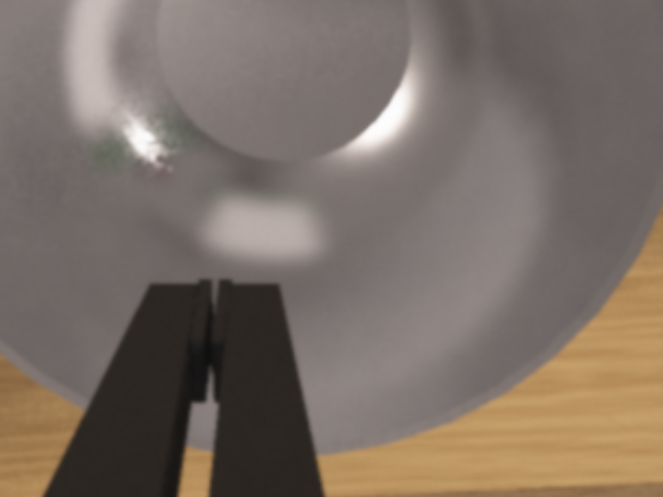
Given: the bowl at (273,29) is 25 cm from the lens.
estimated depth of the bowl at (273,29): 25 cm.
